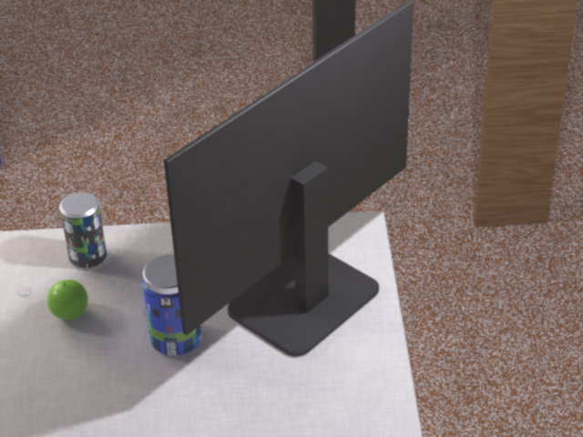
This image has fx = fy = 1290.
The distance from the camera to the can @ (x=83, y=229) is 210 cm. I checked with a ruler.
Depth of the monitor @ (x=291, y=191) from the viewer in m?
1.91 m

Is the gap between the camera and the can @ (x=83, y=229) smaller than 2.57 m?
yes

